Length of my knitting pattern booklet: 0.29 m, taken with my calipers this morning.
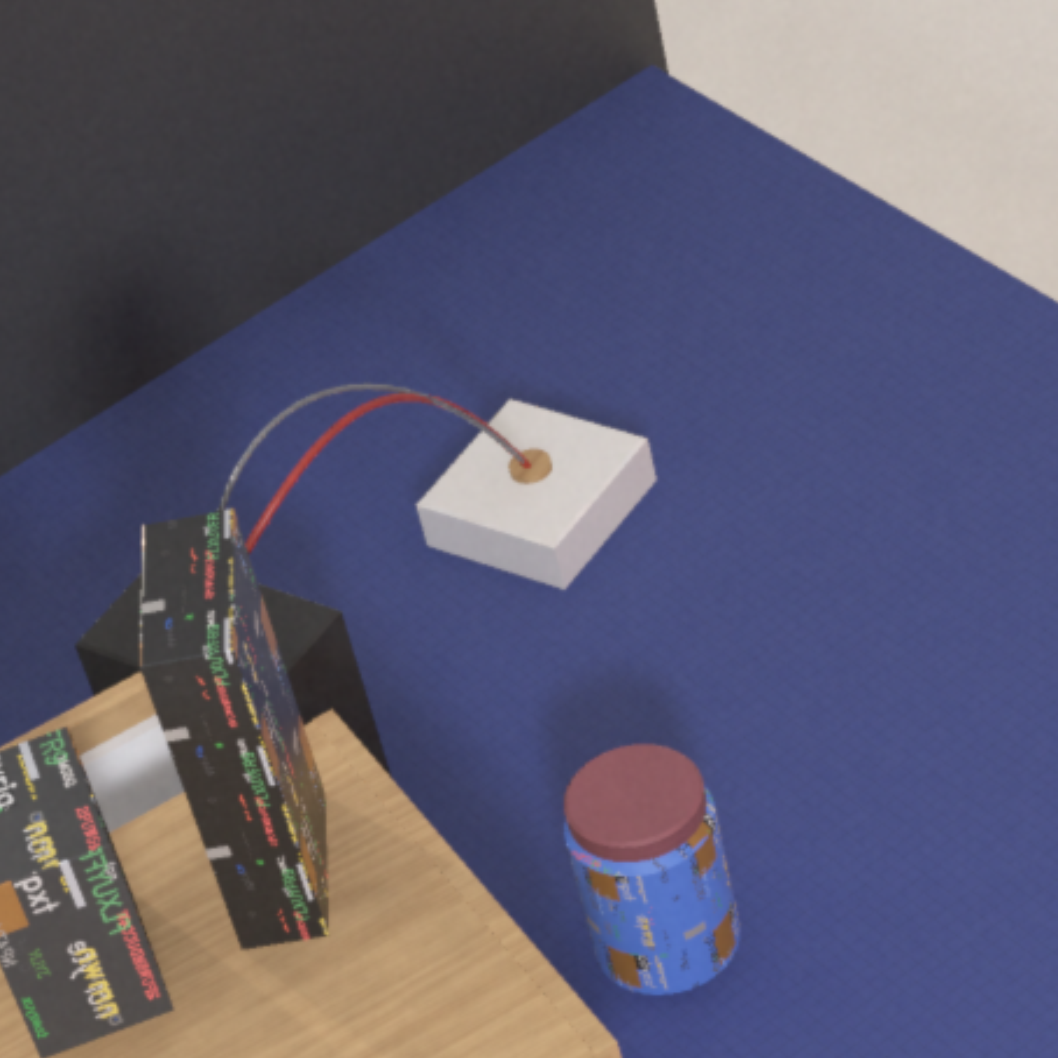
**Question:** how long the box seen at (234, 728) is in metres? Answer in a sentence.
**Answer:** I make the box seen at (234, 728) about 0.2 m.

